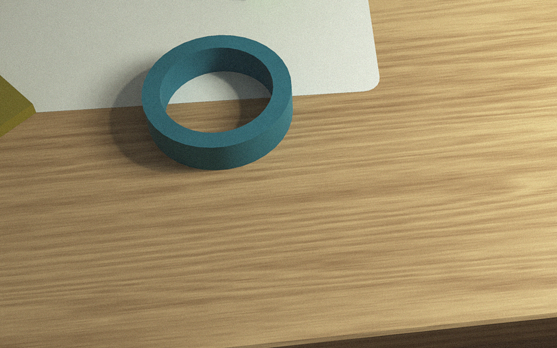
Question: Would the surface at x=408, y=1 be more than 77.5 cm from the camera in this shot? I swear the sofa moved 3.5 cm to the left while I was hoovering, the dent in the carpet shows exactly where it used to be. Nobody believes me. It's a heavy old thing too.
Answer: No.

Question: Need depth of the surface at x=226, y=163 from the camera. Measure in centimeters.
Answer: 58

